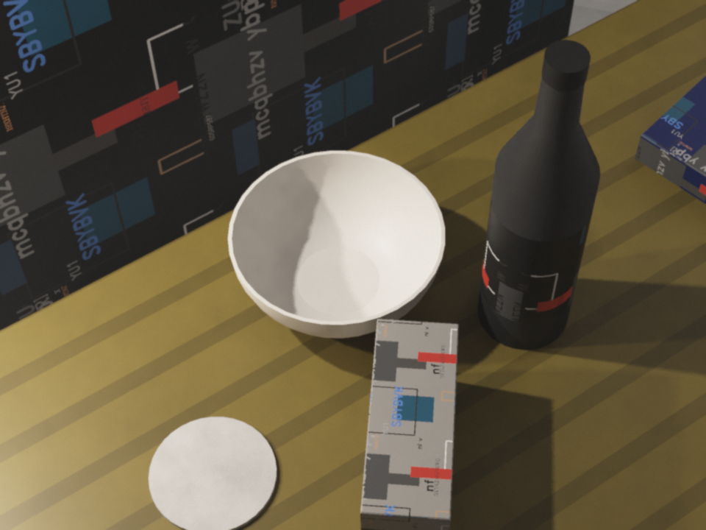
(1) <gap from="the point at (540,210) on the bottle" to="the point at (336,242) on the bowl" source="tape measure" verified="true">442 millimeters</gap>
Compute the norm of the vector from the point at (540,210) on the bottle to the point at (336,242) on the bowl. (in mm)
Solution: 442mm
